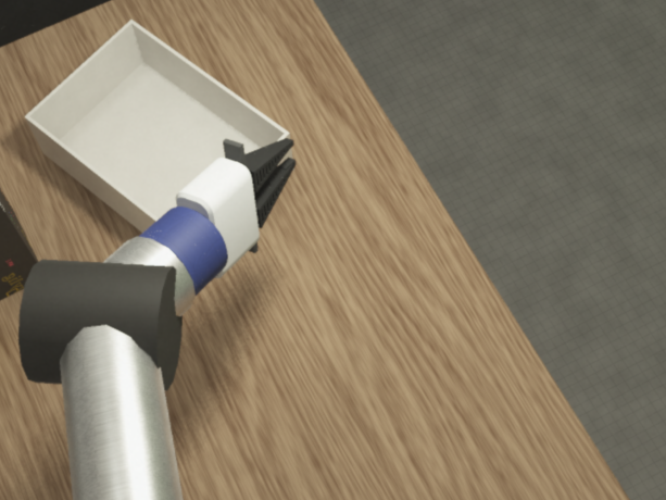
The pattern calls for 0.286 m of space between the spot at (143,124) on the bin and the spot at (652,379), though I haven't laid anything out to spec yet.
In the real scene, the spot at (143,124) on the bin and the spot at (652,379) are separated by 1.109 m, point to point.
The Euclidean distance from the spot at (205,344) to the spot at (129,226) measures 0.175 m.
